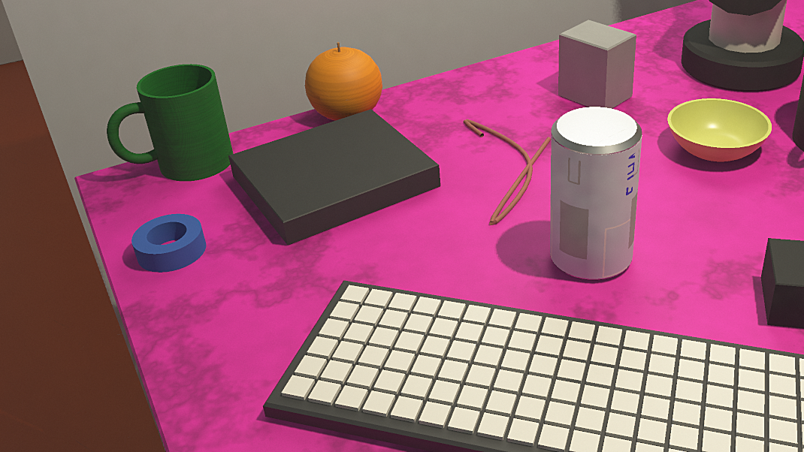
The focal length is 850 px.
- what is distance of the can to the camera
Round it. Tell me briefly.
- I'd estimate 61 cm.
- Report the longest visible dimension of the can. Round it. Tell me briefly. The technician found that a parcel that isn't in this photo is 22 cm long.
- 13 cm end to end.
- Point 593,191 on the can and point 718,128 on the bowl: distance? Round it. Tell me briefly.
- Straight line: 28 cm.
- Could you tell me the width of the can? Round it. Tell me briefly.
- Probably around 6 cm.
